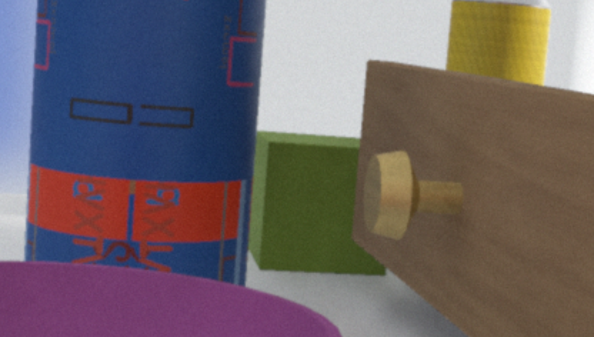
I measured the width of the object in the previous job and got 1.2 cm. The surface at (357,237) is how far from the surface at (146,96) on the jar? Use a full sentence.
The distance from the surface at (146,96) on the jar to the surface at (357,237) is 14.2 cm.
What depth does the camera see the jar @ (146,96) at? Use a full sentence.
The distance from the camera to the jar @ (146,96) is 44.2 cm.
